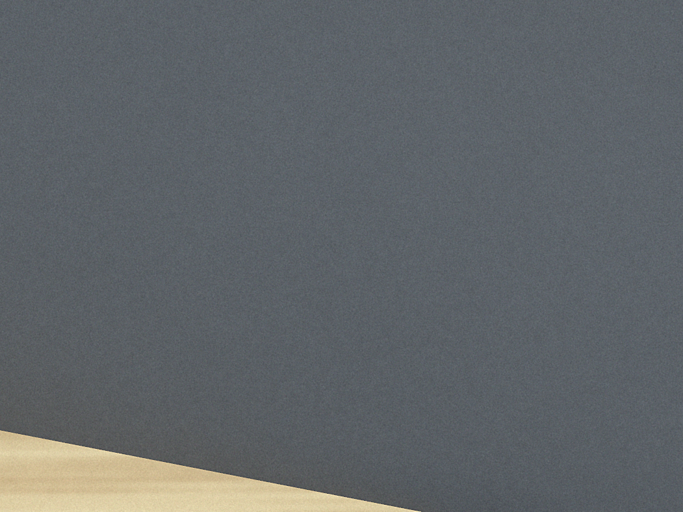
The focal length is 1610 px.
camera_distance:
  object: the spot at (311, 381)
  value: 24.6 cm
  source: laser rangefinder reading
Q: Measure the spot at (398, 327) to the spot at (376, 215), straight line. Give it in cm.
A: 1.9
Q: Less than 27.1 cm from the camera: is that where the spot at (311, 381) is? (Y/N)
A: Y
